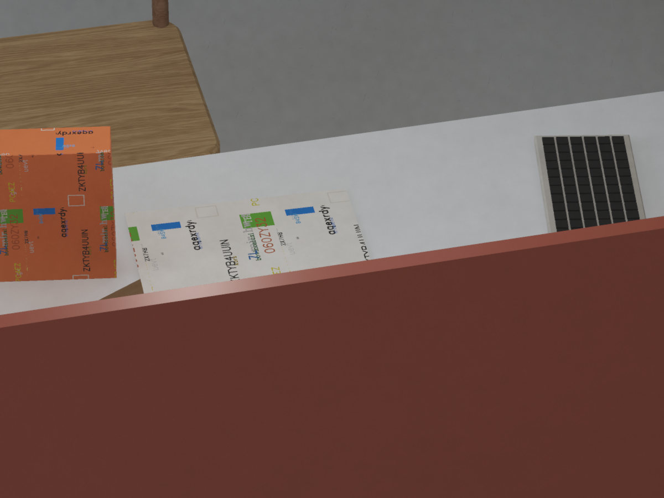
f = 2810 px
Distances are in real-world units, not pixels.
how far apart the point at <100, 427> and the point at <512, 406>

about 0.44 metres

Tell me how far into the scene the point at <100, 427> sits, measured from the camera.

about 2.86 metres

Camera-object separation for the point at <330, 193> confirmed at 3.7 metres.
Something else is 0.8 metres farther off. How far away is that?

4.5 metres

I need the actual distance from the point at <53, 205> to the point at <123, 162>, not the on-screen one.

about 0.95 metres

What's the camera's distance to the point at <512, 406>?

about 2.95 metres

